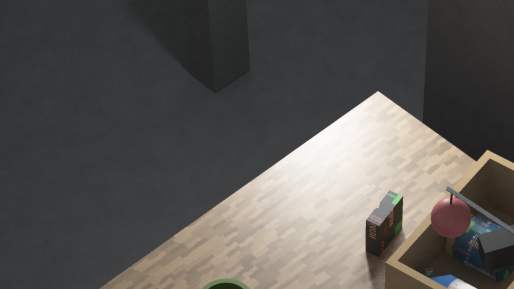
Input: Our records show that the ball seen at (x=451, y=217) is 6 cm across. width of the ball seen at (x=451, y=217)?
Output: 6 cm
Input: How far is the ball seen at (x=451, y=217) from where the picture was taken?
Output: It's 262 cm away.
